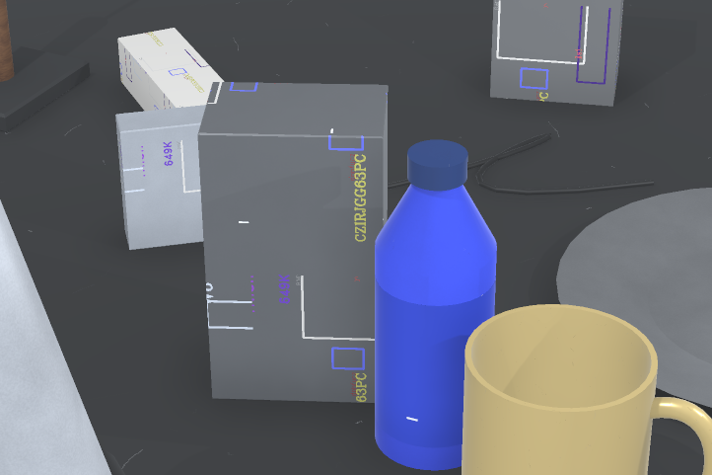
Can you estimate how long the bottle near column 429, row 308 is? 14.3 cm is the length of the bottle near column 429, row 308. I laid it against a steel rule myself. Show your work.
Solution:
Actual size ≈ 14.3 cm (as stated)
There's nothing to calculate: the length is 14.3 cm.
